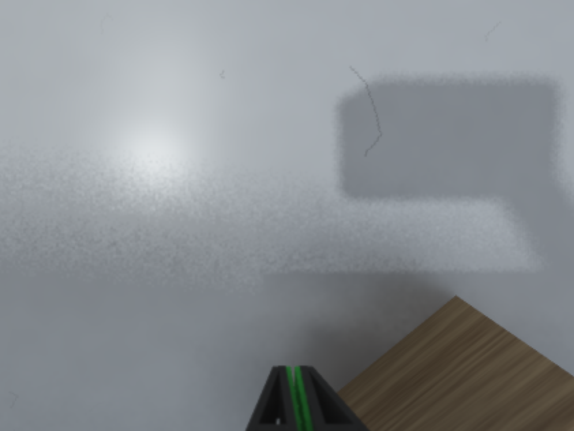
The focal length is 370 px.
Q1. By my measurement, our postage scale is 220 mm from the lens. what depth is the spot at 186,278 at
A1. 146 mm

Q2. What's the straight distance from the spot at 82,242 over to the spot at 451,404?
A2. 140 mm

